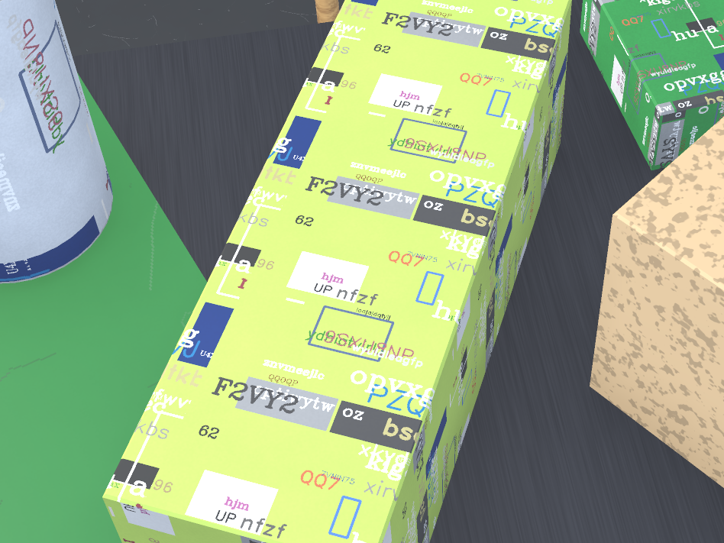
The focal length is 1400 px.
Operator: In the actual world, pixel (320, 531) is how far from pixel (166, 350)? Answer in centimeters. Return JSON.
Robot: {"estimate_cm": 13.7}
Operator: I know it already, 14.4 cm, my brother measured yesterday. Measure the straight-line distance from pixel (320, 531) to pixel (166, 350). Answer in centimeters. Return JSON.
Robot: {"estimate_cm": 14.4}
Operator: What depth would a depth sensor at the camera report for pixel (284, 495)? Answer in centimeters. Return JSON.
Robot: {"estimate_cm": 36.6}
